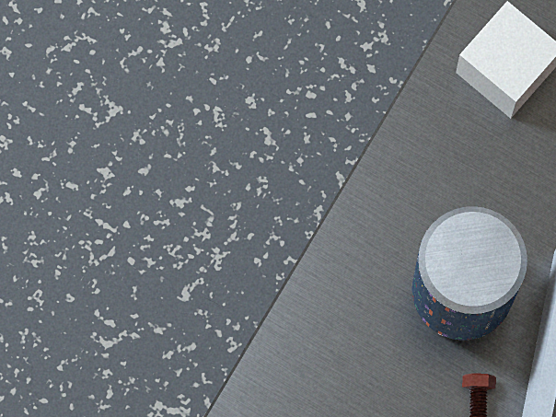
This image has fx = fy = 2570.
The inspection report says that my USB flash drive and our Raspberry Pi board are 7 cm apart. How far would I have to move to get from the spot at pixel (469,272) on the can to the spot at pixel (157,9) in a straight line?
92 cm
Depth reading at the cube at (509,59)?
165 cm
